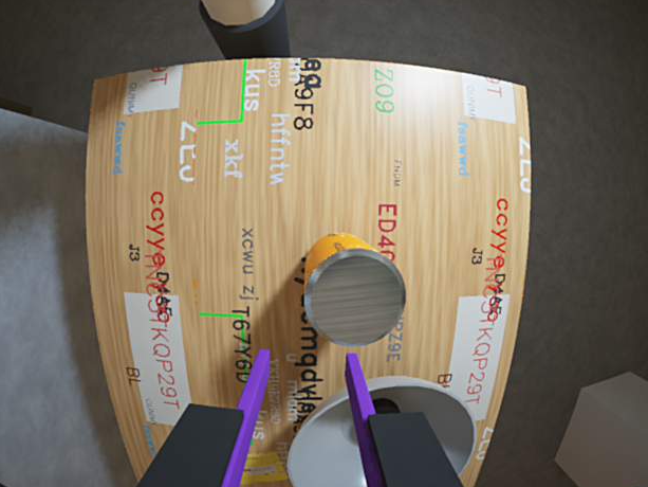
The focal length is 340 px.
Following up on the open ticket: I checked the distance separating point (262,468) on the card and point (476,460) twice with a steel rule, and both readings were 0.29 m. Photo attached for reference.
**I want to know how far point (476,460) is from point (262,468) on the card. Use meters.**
0.29 m

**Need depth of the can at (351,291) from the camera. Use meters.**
approx. 0.203 m

